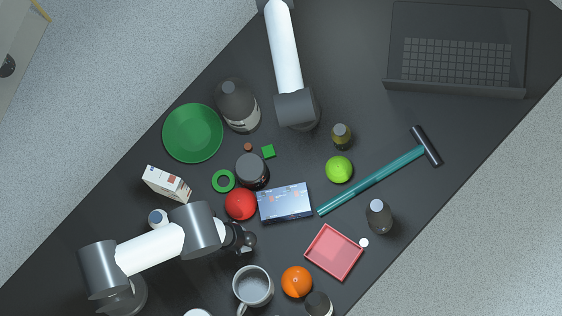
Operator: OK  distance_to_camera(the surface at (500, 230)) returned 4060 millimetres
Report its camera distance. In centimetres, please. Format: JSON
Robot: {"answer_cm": 406}
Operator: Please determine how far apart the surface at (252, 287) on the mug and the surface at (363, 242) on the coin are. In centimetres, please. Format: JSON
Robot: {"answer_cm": 26}
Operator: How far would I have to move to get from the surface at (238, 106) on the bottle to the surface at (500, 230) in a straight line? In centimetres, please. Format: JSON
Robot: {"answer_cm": 110}
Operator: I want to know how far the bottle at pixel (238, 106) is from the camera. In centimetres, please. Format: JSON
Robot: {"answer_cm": 324}
